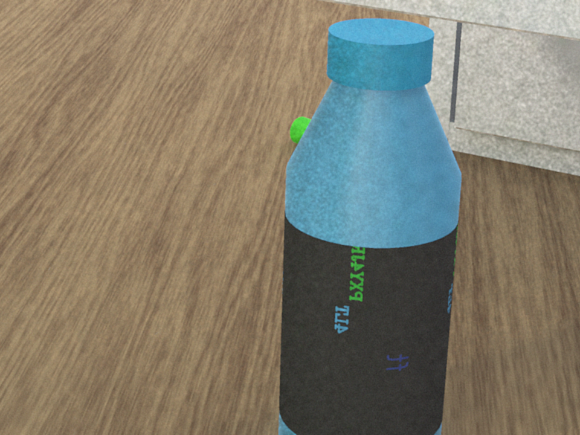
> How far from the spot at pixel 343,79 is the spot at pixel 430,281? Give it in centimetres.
Around 6.4 cm.
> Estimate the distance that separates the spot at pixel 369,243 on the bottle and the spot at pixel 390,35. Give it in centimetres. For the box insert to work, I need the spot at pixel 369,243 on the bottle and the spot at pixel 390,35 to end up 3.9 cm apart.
Looks like 5.9 cm.
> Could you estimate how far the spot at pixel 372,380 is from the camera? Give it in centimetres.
Approximately 40.2 cm.
